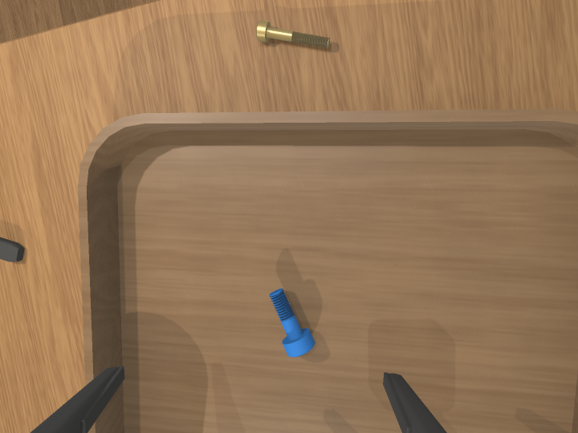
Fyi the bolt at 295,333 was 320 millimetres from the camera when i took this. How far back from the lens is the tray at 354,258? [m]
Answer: 0.325 m.
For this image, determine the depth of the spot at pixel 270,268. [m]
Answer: 0.338 m.
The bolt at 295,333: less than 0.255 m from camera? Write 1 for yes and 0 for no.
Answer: 0
